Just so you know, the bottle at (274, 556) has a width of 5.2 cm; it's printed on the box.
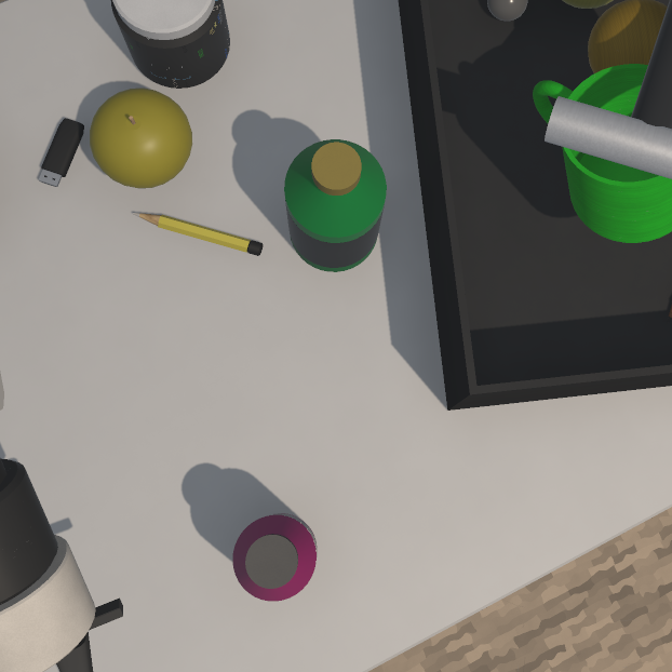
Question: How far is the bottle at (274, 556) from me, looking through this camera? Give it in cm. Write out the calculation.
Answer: True span = 5.2 cm (given)
Endpoints: (244, 588), (307, 525)
Apparent span = √((307 − 244)² + (588 − 525)²) = 89 px
Focal length ≈ 1070 px
Depth = focal length × true span / apparent span = 1070 × 5.2 / 89 = 62.5 cm
